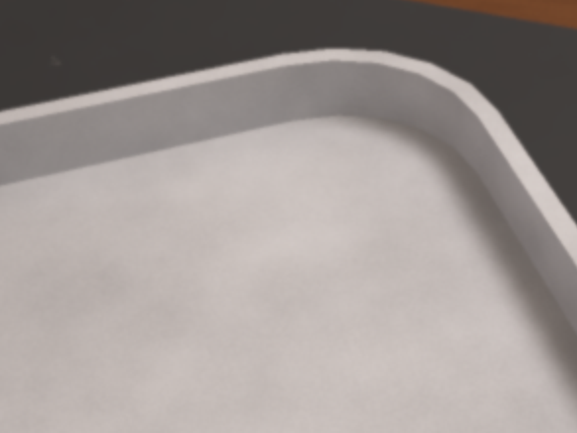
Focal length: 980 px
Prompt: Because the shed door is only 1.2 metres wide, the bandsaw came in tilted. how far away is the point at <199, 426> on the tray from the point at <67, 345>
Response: Approximately 0.043 metres.

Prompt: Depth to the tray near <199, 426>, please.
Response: Approximately 0.222 metres.

